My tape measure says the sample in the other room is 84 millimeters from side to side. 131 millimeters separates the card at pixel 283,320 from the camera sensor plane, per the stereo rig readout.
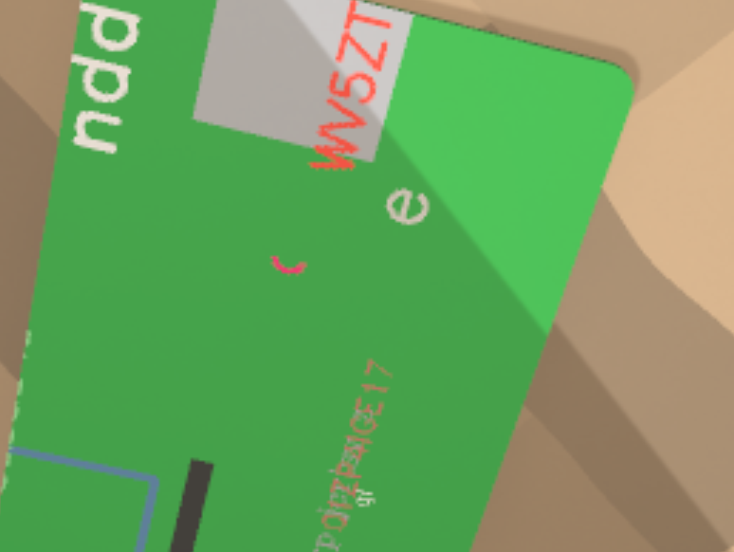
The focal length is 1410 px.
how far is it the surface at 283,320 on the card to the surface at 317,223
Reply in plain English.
Straight line: 10 millimeters.
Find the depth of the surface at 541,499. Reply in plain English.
The depth is 141 millimeters.
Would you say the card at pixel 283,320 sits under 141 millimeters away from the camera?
yep
